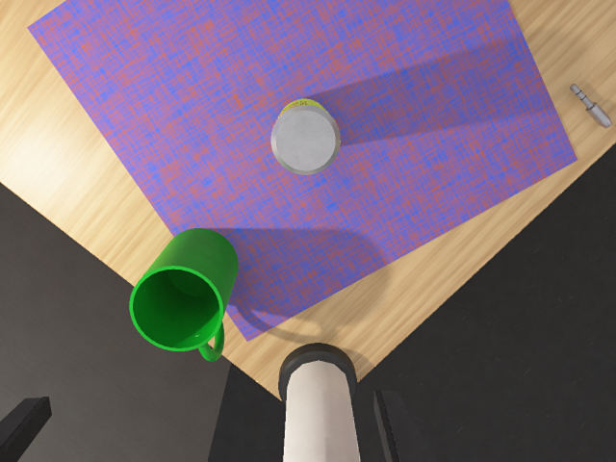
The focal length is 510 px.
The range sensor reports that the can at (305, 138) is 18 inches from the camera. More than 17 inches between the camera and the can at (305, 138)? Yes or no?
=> yes
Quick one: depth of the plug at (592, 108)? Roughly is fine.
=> The camera is 24 inches from the plug at (592, 108).
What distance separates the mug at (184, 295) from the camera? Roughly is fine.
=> 26 inches from the camera.
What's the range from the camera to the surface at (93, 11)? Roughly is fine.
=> The depth is 22 inches.
